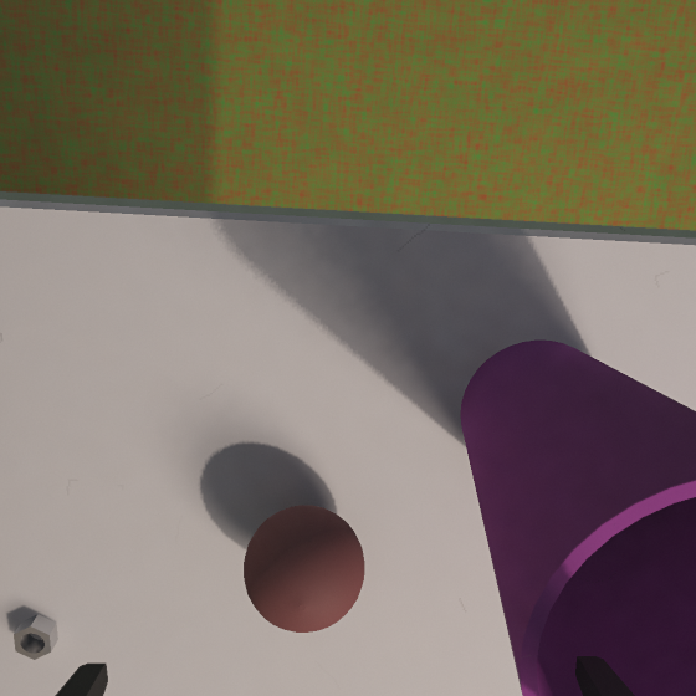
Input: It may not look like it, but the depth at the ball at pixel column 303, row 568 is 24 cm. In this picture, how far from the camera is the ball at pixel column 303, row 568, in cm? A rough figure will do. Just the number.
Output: 24
